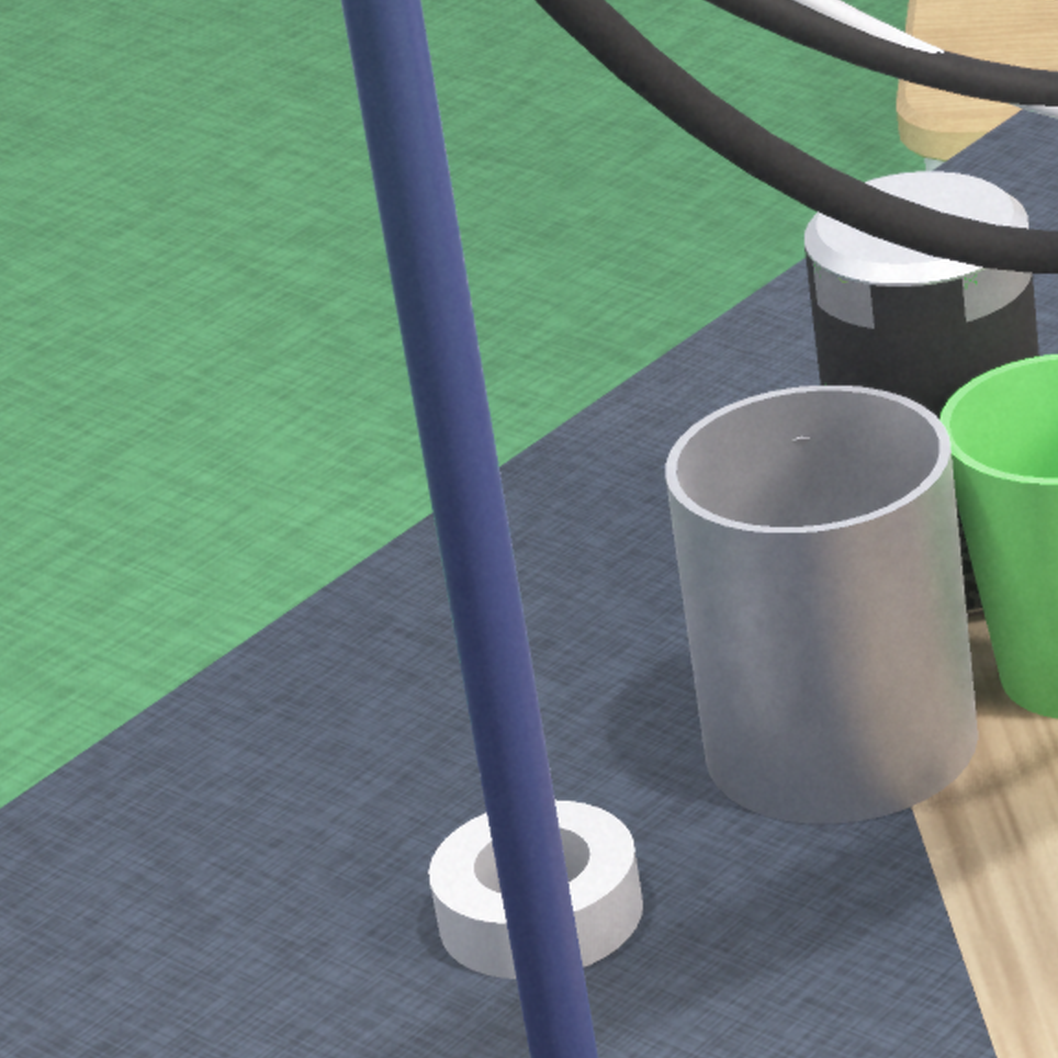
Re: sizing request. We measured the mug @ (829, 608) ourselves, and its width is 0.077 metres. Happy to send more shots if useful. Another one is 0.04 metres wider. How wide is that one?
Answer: 0.117 metres
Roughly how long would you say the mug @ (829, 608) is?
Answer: 0.124 metres
